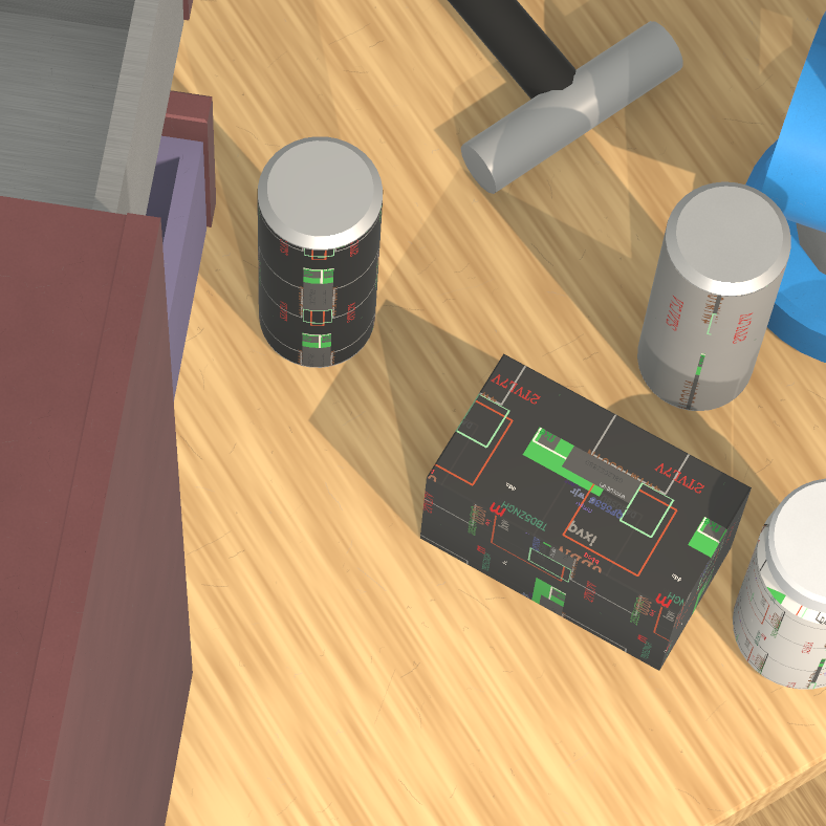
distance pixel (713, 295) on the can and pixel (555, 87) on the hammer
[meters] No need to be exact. 0.2
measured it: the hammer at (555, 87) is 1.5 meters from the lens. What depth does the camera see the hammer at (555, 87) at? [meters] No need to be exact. 1.5
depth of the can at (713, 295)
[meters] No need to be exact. 1.4
